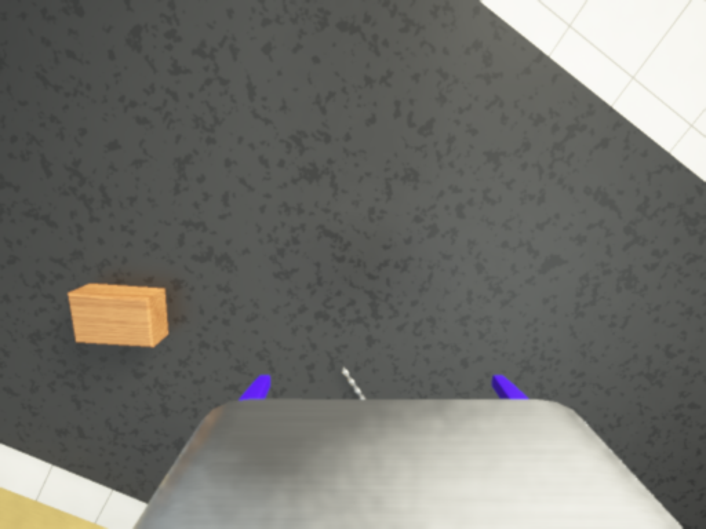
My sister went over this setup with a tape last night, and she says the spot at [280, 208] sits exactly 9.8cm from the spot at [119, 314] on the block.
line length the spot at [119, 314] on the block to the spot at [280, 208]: 9.8cm
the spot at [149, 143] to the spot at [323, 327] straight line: 12.9cm
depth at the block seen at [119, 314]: 16.5cm
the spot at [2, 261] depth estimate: 17.4cm
